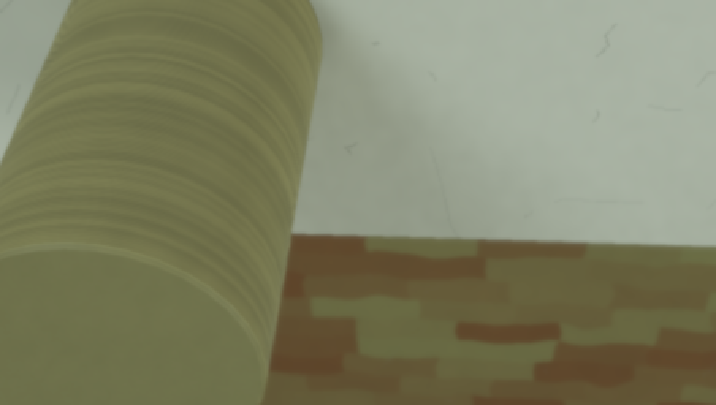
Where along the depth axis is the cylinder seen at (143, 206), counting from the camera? 19.5 cm
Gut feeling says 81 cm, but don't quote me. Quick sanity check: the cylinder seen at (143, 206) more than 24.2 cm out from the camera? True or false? false
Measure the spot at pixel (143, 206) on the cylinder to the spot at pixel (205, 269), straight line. 1.3 cm
